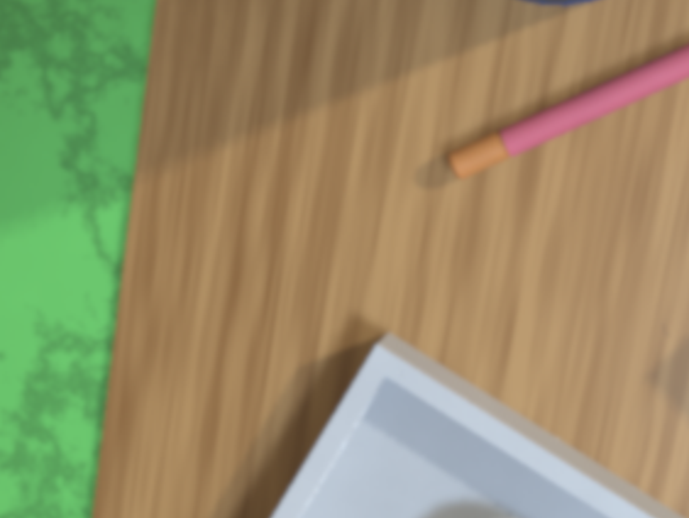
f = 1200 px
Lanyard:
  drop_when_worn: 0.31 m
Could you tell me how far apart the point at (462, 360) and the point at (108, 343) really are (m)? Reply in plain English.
I'd say 0.098 m.
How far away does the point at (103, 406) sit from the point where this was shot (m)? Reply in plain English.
Roughly 0.335 m from the viewpoint.
